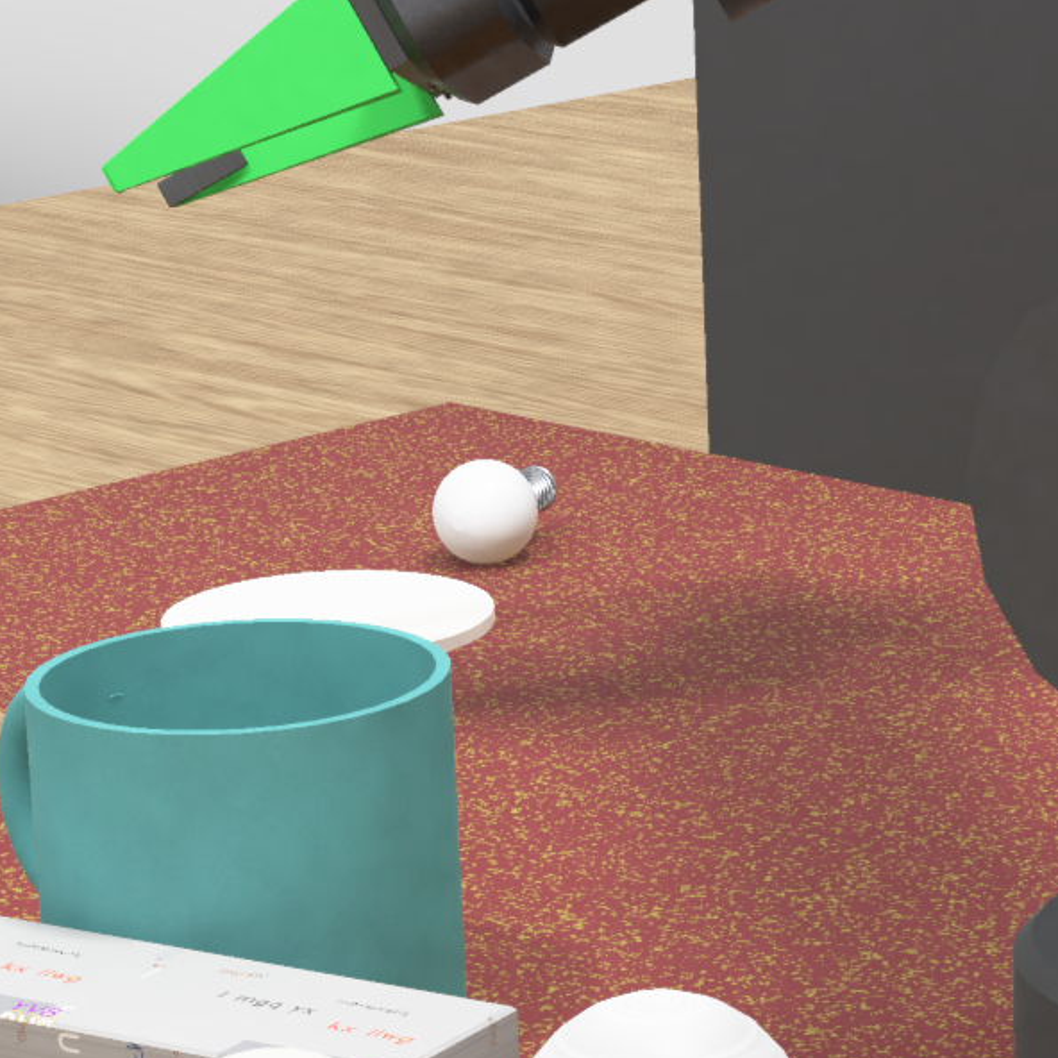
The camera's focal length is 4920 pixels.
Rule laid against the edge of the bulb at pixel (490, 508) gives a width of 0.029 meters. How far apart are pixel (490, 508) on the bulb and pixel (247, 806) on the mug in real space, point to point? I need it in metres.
0.439 meters

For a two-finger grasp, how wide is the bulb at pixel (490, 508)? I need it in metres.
0.029 meters

